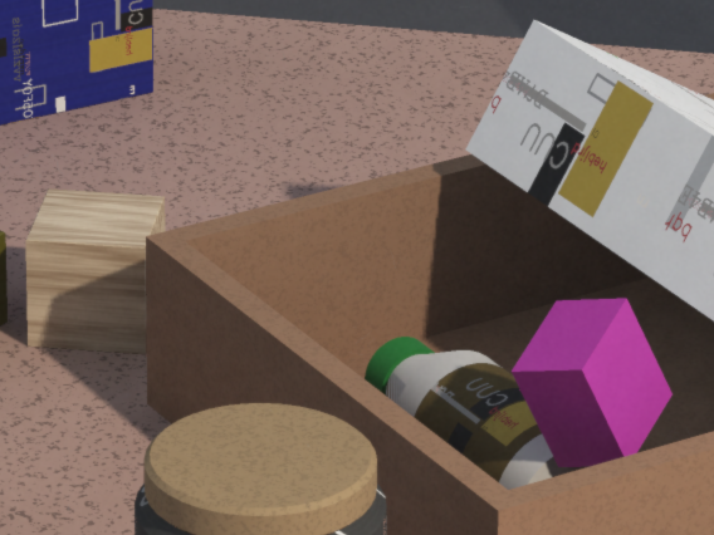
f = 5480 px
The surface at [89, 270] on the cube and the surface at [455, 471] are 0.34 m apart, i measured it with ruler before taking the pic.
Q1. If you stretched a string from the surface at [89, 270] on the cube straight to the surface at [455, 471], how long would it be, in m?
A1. According to the information above, 0.34 m.

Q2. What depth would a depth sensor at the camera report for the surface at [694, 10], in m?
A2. The depth is 5.22 m.

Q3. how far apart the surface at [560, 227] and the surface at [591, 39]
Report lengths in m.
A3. It comes to 2.44 m.

